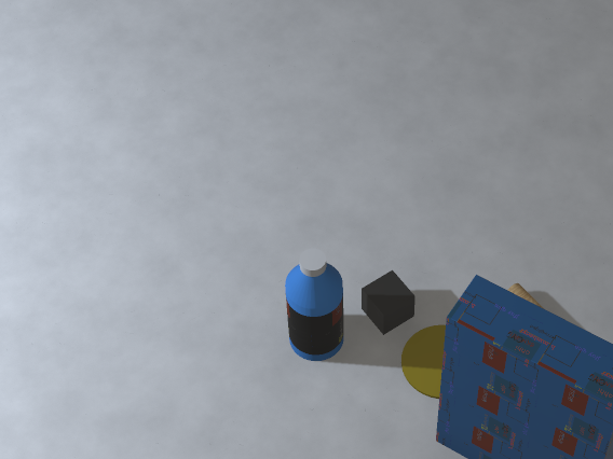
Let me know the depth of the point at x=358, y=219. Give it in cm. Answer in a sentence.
The point at x=358, y=219 is at a depth of 188 centimeters.
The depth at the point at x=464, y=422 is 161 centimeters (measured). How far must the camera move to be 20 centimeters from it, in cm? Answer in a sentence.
That would be 141 centimeters.
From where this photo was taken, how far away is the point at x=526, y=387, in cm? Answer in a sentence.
The z-distance from the camera to the point at x=526, y=387 is 147 centimeters.
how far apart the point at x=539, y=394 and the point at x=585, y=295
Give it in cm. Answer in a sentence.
The straight-line distance between the point at x=539, y=394 and the point at x=585, y=295 is 35 centimeters.
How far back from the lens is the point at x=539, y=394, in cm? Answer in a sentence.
The point at x=539, y=394 has a depth from the camera of 147 centimeters.
